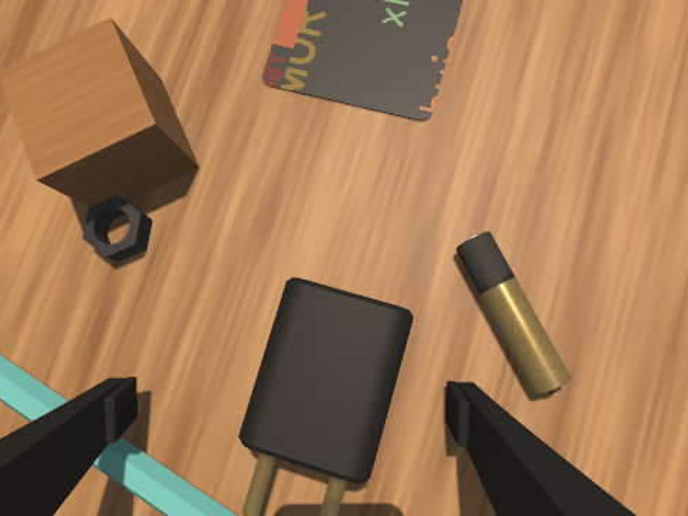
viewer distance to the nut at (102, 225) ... 0.17 metres
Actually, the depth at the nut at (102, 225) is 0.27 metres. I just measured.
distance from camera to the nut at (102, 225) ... 0.27 metres
